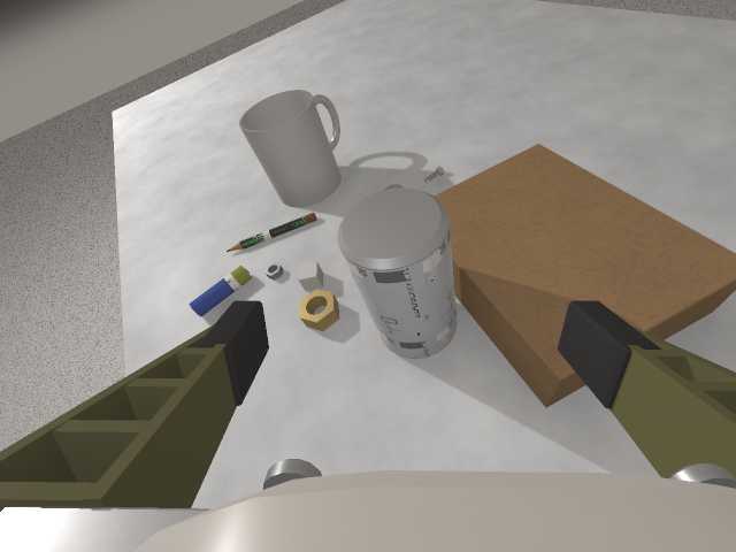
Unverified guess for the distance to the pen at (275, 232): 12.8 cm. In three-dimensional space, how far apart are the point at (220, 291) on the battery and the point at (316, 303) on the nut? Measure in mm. 110 mm
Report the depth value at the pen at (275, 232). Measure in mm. 398 mm
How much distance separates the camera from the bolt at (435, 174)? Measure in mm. 394 mm
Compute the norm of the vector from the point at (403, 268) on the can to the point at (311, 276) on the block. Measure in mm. 165 mm
